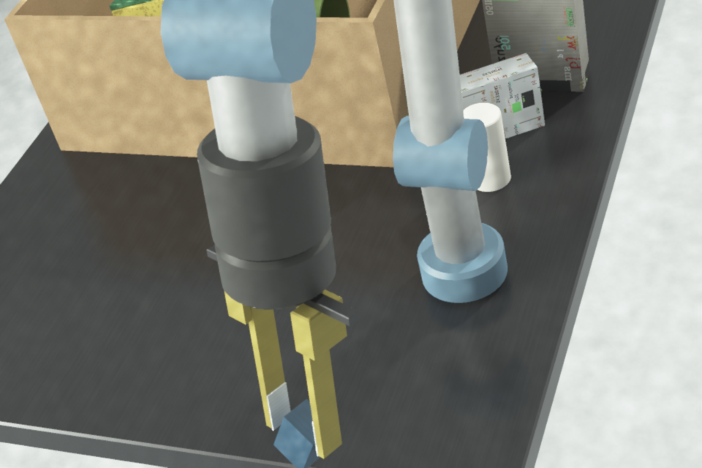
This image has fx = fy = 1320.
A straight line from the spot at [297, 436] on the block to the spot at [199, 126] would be 0.576 m long.
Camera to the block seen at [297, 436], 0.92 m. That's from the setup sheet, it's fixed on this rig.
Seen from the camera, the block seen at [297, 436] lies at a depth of 0.92 m.
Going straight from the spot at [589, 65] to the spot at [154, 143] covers 0.503 m.
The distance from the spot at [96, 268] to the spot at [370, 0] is 0.535 m.
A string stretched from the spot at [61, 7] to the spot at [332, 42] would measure 0.391 m.
